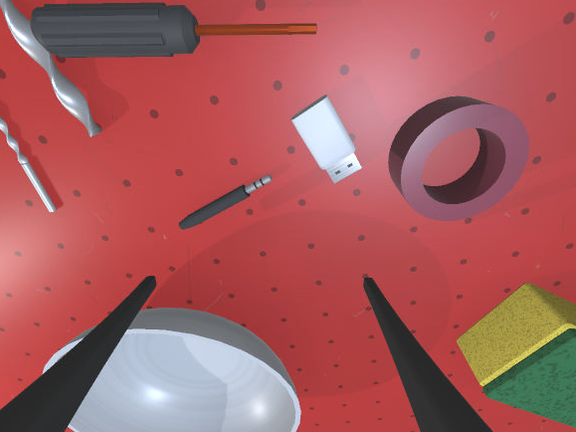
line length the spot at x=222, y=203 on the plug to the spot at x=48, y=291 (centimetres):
13
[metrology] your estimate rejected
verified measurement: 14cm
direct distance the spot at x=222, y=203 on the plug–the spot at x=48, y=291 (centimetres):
14
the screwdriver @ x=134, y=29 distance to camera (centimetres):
11
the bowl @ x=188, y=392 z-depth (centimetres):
23
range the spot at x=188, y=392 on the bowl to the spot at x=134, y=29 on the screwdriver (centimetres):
24
